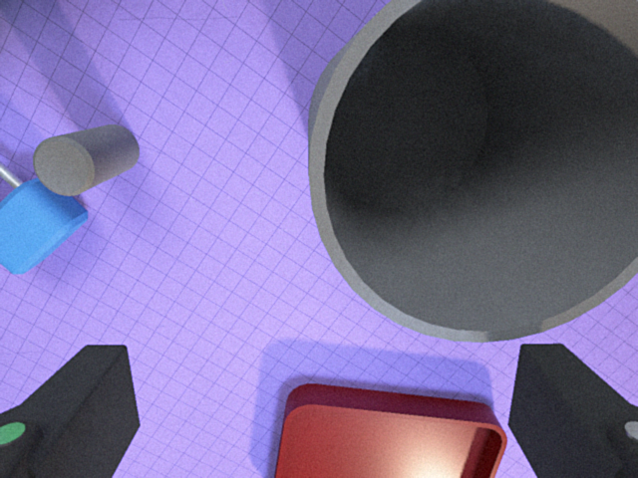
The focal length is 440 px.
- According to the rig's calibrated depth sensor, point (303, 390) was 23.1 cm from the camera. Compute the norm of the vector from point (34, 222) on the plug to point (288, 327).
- 12.1 cm.
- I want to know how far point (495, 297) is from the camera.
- 11.5 cm.
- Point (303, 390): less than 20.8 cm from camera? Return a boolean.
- False
